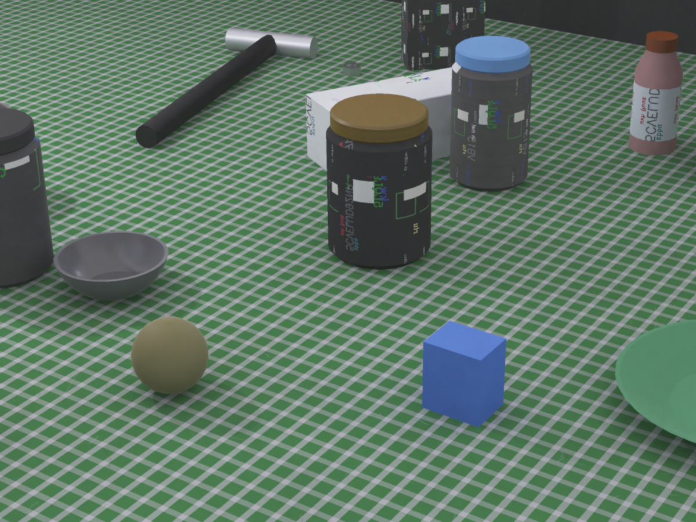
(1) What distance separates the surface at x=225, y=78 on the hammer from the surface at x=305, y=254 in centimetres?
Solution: about 41.3 cm
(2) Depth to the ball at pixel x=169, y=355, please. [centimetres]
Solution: about 97.8 cm
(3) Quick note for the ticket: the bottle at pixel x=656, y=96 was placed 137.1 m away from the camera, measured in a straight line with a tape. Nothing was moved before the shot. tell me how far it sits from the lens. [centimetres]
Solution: About 137.1 cm, going by the photo. Is 137.1 m a typo?
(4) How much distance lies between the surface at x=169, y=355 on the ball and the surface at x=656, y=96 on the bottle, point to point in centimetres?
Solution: about 62.3 cm
